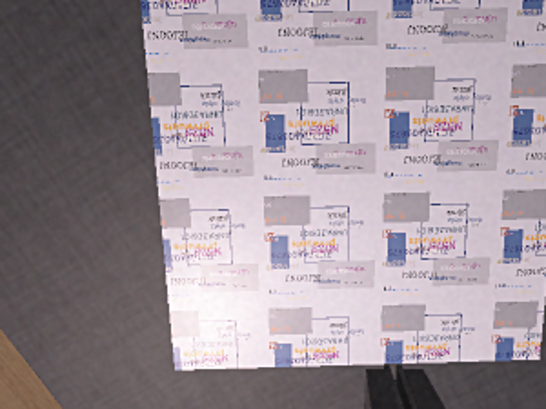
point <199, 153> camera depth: 28.4 centimeters.
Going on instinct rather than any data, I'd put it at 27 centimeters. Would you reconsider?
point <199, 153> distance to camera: 28.4 centimeters.
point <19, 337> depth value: 30.8 centimeters.
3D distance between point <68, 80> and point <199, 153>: 7.3 centimeters.
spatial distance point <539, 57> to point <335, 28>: 10.3 centimeters.
